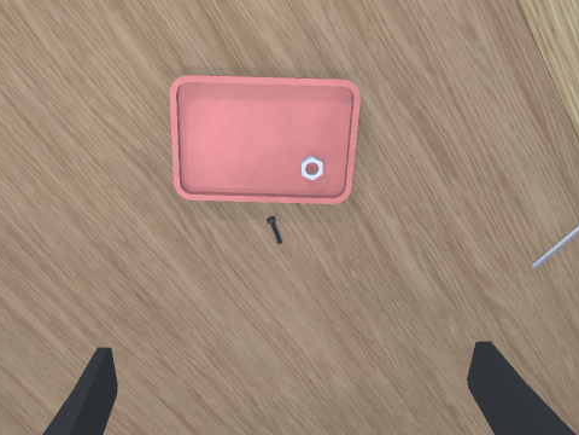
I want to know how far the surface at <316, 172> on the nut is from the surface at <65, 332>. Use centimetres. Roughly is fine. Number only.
27
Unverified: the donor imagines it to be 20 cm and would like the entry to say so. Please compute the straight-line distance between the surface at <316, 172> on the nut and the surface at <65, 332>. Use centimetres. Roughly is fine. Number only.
27
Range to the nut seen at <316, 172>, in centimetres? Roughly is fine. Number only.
35
